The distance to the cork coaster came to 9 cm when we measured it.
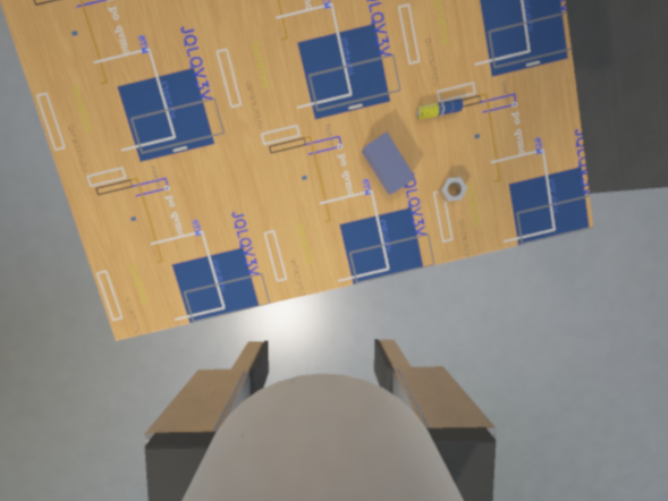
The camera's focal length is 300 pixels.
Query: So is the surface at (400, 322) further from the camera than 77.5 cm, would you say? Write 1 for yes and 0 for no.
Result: 1
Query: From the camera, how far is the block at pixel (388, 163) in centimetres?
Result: 33.9 cm
